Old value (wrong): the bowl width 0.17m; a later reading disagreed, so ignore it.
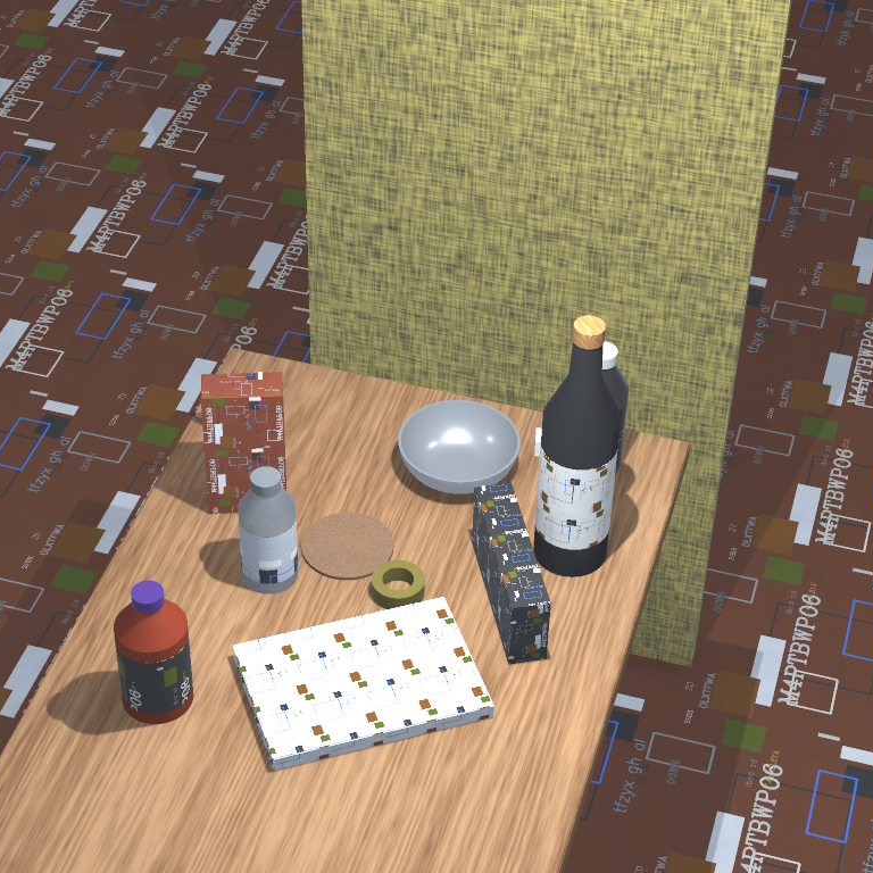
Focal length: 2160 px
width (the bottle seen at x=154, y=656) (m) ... 0.07
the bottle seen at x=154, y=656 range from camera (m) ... 1.99
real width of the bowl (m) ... 0.13
